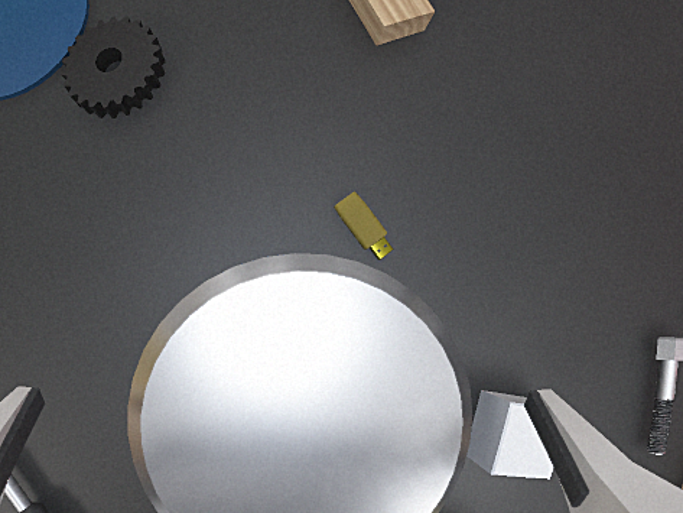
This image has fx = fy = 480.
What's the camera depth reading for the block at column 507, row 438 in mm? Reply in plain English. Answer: 177 millimeters or so.
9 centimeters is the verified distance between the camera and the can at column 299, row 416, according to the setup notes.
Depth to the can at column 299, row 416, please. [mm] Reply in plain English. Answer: 90 millimeters, as you mentioned.
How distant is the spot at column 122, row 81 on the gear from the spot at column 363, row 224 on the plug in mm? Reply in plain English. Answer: 124 millimeters
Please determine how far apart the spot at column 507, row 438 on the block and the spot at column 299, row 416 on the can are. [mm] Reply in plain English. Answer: 124 millimeters
